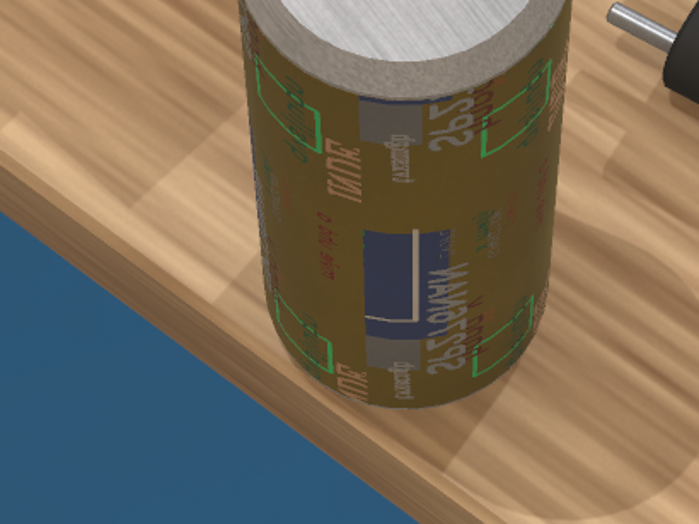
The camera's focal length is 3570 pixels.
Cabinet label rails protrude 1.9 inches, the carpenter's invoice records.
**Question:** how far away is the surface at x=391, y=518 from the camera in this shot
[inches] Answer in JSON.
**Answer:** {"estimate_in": 54.6}

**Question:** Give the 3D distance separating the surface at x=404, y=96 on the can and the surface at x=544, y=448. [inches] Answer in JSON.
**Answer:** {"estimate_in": 5.2}

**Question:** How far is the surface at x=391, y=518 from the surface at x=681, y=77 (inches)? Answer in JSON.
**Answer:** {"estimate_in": 28.6}

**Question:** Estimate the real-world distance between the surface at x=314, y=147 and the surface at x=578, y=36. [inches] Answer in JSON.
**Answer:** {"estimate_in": 5.4}

